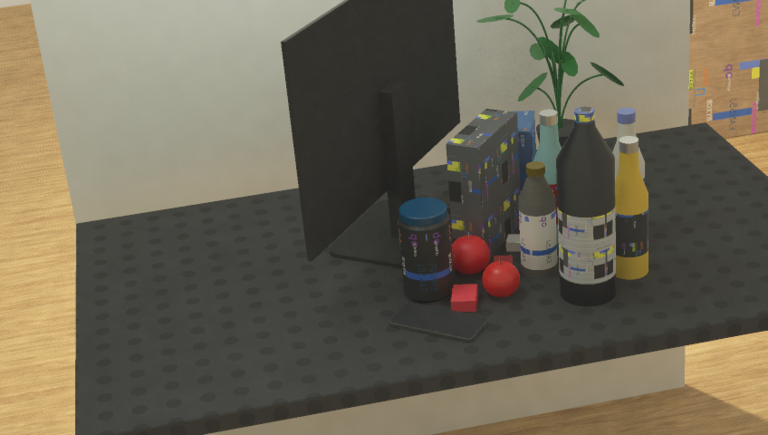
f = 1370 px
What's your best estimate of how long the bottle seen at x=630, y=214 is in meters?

0.24

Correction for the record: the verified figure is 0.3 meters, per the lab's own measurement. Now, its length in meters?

0.3

